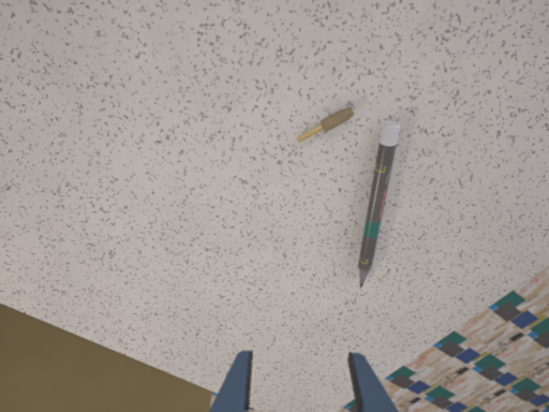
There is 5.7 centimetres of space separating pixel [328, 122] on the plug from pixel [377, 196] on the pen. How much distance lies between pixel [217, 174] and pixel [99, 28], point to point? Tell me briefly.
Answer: 9.7 centimetres
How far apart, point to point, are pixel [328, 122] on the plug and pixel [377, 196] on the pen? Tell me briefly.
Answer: It comes to 5.7 centimetres.
